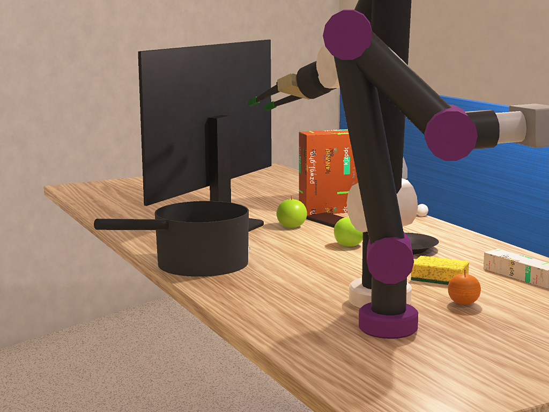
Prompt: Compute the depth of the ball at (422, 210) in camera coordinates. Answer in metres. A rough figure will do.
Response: 2.4 m

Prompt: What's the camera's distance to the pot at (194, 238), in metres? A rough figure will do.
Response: 1.9 m

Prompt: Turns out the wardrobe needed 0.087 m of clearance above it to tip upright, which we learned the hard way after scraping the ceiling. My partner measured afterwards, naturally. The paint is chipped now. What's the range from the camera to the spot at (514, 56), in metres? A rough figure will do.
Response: 4.7 m

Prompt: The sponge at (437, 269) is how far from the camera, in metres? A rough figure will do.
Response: 1.8 m

